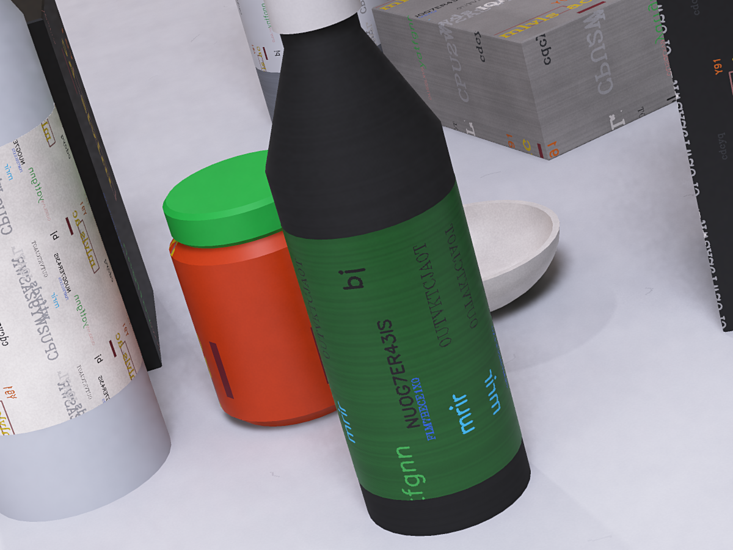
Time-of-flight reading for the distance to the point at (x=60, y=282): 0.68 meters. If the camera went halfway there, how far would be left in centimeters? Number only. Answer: 34
